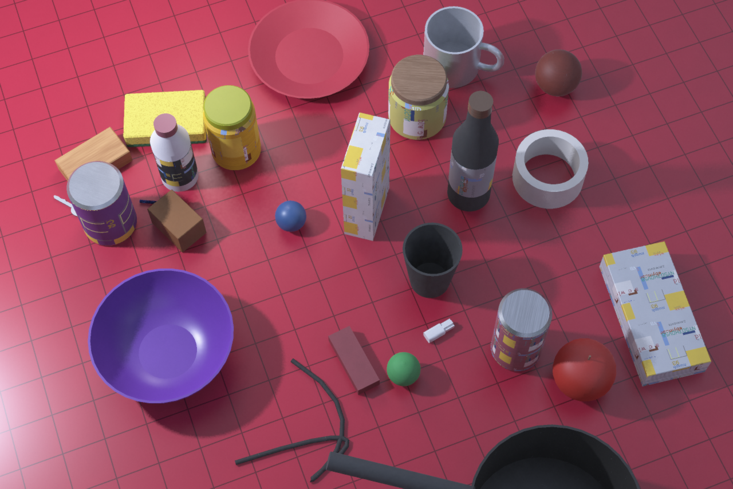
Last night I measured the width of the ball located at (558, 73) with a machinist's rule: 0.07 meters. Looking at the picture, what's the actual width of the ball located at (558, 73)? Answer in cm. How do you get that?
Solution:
Real size = 7.0 cm (given)
Answer: 7.0 cm
